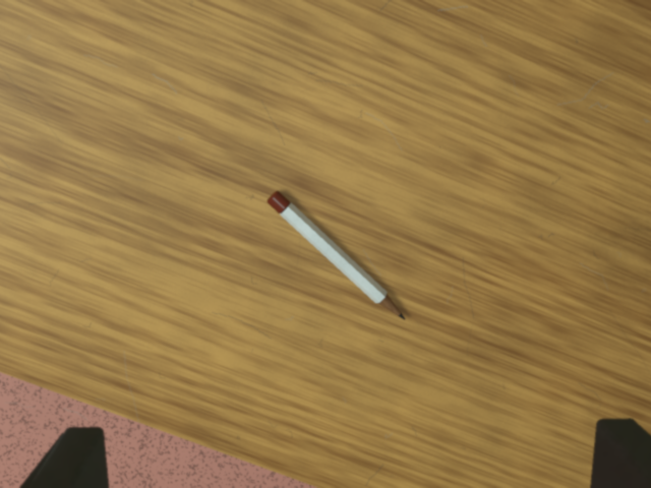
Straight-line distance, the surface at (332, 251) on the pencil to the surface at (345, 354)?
About 7 centimetres.
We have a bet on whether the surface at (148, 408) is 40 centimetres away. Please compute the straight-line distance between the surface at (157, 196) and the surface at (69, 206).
About 5 centimetres.
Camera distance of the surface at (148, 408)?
About 43 centimetres.
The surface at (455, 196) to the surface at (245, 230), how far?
About 12 centimetres.
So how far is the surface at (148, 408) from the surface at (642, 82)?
About 35 centimetres.
